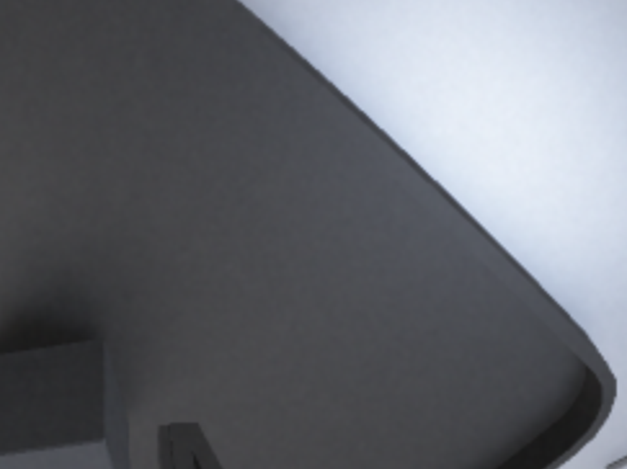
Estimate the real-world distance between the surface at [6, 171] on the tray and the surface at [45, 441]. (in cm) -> Straight line: 5.7 cm.
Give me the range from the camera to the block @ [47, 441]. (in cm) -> About 15.9 cm.
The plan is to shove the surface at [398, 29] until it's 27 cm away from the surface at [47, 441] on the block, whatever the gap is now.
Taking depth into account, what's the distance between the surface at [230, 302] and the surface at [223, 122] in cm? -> ~4.6 cm
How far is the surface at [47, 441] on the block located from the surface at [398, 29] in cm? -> Straight line: 11.1 cm.
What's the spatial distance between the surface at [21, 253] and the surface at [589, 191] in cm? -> Estimated: 13.7 cm.
